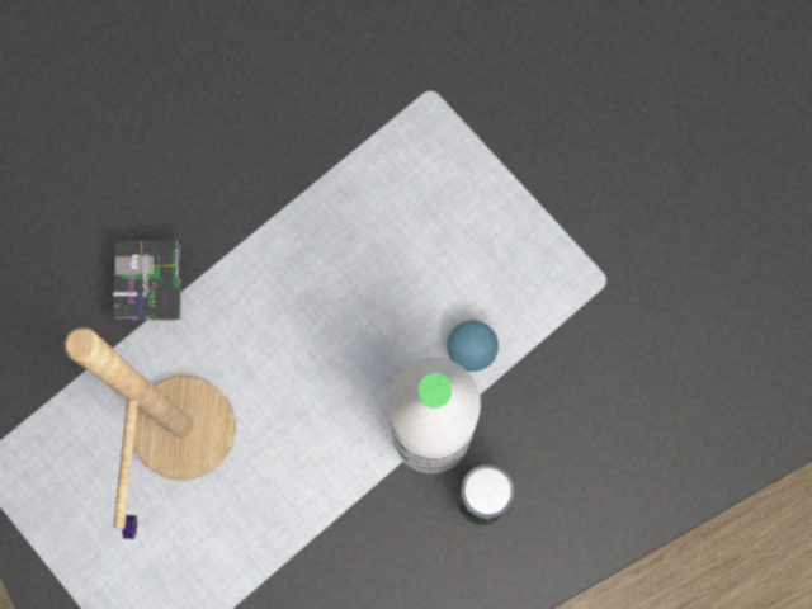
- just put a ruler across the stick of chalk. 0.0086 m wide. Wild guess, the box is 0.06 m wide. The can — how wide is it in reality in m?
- Close to 0.05 m.
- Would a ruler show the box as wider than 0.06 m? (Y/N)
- Y.
